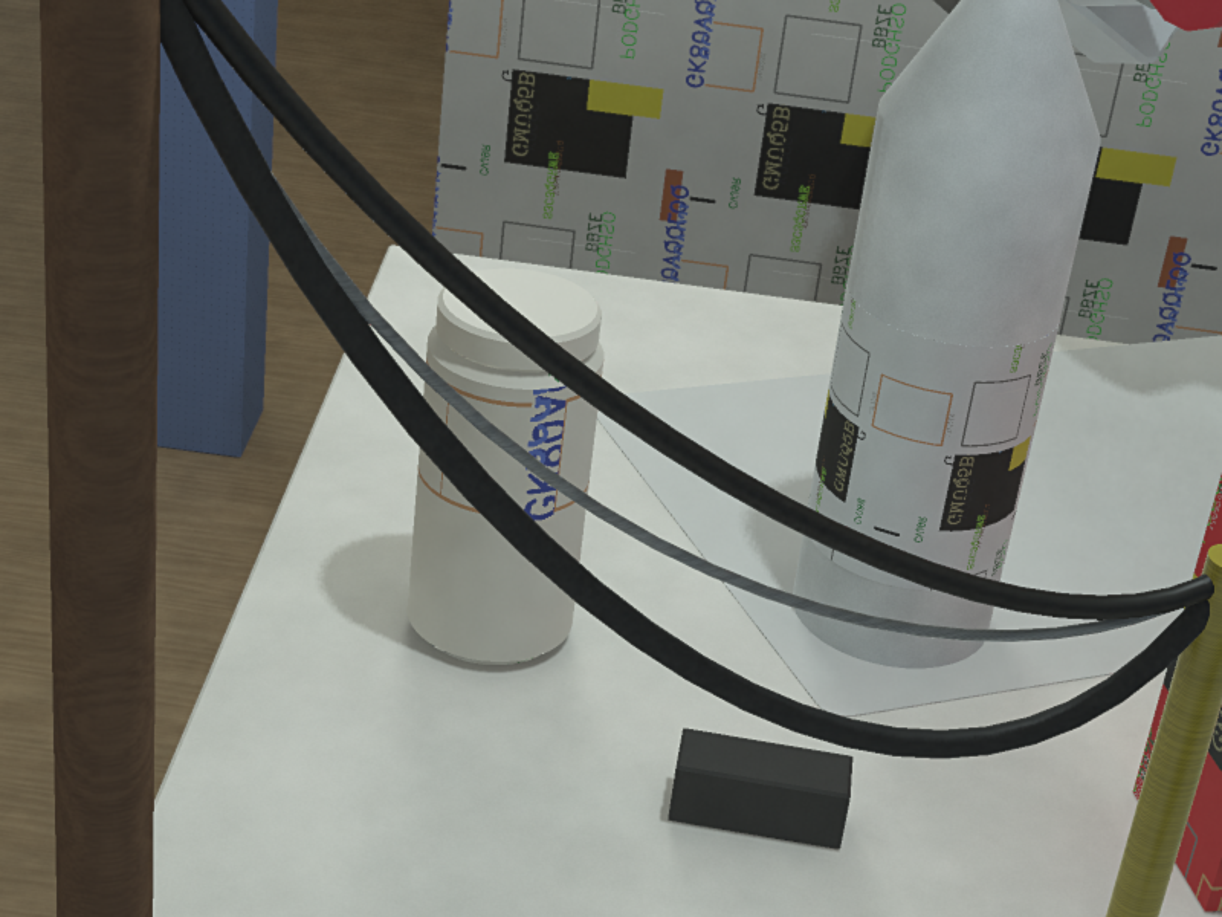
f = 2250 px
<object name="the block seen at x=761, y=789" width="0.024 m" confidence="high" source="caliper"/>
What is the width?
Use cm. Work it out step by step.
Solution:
True size ~ 2.4 cm (as stated)
There's nothing to calculate: the width is 2.4 cm.
